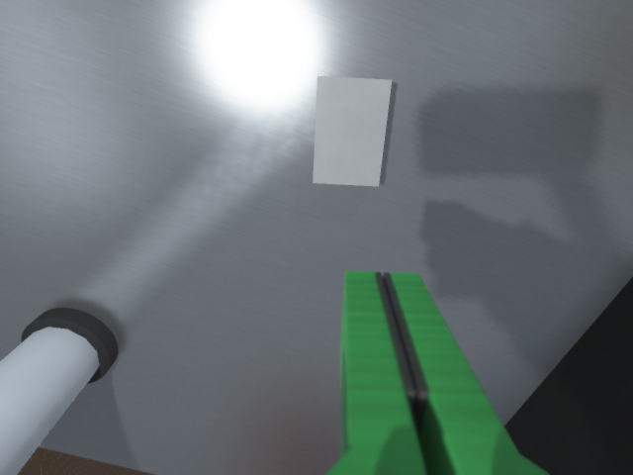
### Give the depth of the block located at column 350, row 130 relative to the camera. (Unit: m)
approx. 0.252 m

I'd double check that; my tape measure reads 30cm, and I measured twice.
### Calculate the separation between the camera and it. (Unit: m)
0.3 m

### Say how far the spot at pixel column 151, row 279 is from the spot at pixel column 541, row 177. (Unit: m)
approx. 0.433 m

